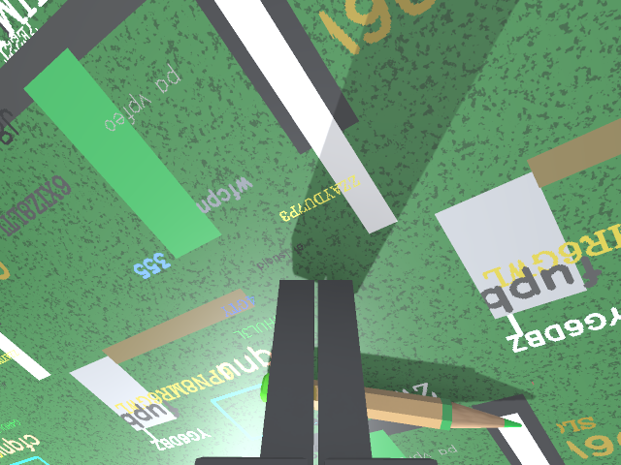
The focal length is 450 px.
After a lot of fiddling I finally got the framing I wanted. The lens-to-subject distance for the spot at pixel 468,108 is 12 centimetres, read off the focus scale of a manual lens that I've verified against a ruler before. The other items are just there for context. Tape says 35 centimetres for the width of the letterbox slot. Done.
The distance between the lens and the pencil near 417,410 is 17 centimetres.
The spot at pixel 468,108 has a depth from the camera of 12 centimetres.
